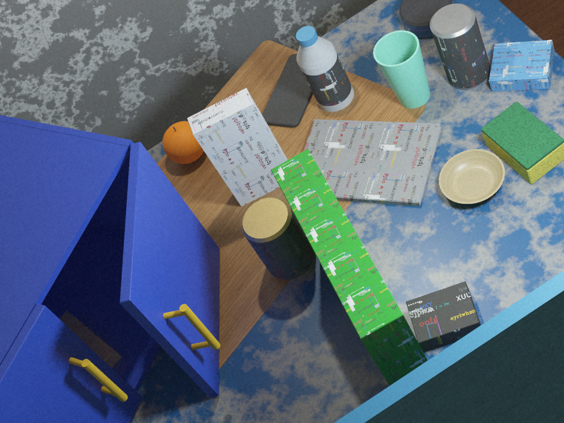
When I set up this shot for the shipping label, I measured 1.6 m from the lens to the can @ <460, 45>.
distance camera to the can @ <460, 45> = 1.6 m.
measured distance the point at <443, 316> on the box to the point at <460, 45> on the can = 0.42 m.
